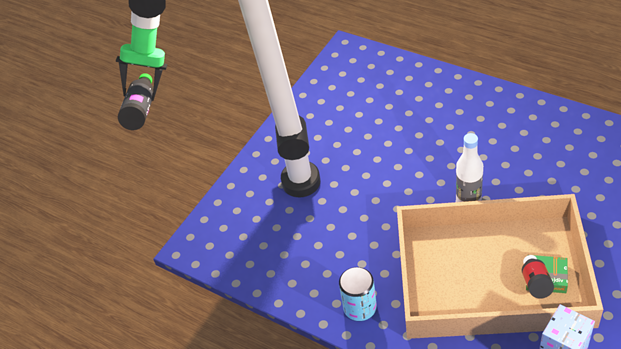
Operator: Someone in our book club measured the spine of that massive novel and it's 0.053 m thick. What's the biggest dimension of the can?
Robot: That's around 0.12 m.
